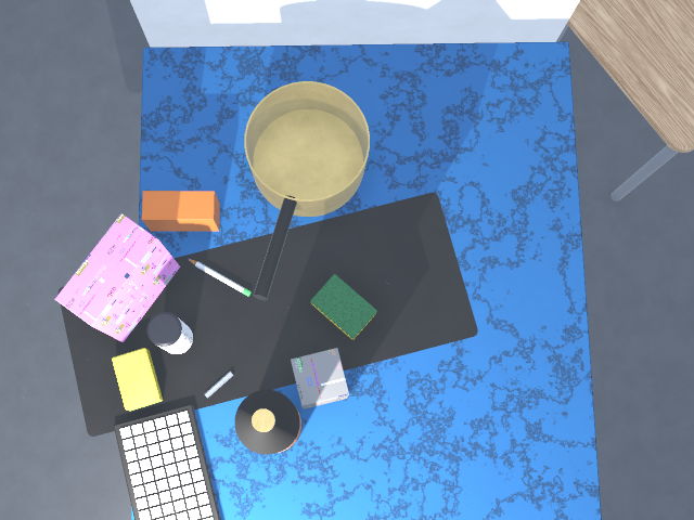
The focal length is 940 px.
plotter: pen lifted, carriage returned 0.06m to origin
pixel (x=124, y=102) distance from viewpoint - 2.51m
